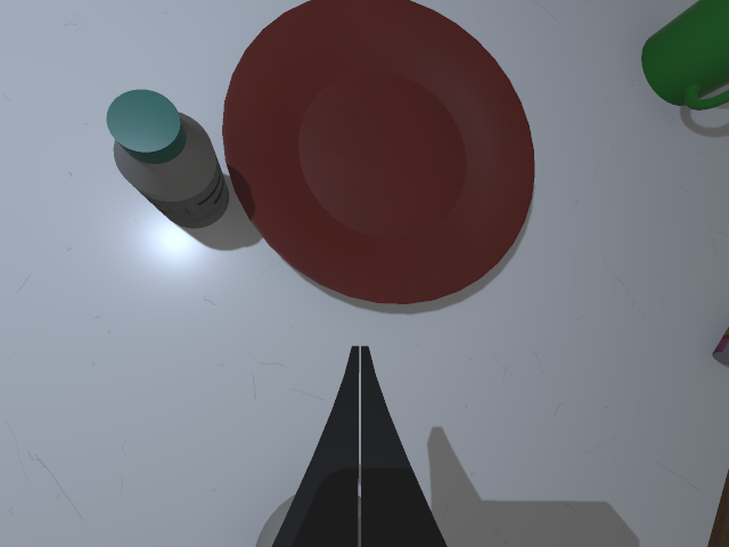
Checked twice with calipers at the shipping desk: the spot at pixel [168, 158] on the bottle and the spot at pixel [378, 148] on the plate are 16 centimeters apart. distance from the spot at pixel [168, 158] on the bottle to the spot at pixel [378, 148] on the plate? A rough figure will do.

16 centimeters

